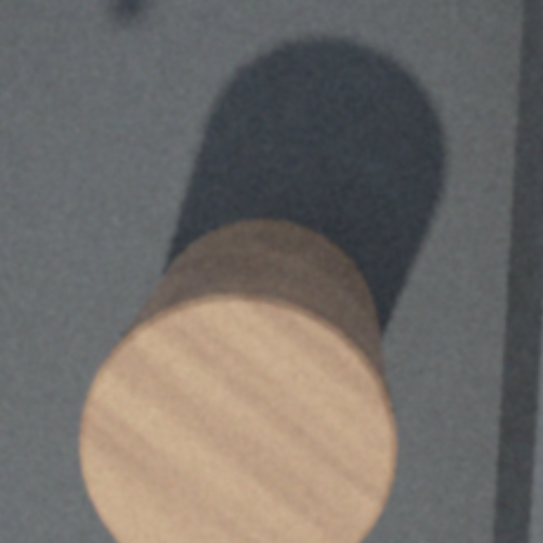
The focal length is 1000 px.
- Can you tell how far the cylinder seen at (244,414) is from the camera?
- The distance from the camera to the cylinder seen at (244,414) is 0.134 m.
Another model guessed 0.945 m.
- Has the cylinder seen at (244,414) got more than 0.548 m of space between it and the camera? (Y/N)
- N
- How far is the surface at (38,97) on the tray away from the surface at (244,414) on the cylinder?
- In the real scene, the surface at (38,97) on the tray and the surface at (244,414) on the cylinder are separated by 0.078 m, point to point.
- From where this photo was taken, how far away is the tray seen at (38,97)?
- The camera sees the tray seen at (38,97) at a depth of 0.181 m.
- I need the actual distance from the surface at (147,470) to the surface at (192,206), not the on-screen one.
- A string stretched from the surface at (147,470) to the surface at (192,206) would measure 0.061 m.
